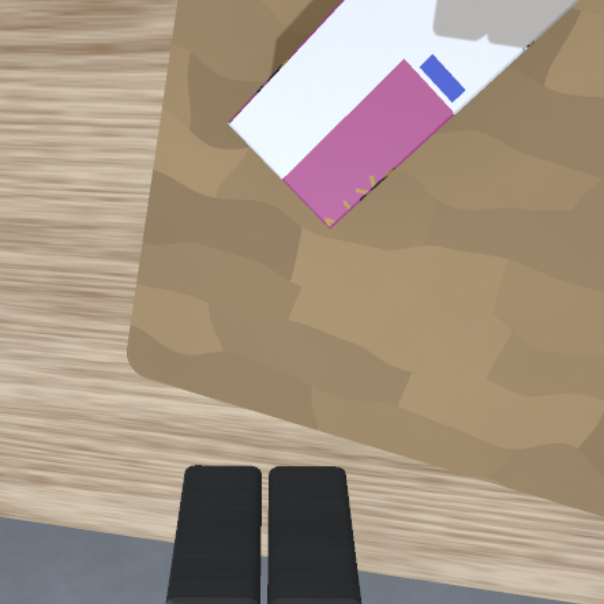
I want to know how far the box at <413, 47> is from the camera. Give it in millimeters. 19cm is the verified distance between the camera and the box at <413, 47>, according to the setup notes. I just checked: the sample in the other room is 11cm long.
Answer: 190 mm
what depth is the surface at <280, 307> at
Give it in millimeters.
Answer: 275 mm
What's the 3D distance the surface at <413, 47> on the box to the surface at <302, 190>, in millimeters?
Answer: 48 mm
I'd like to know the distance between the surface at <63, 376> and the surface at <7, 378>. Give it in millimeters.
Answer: 27 mm
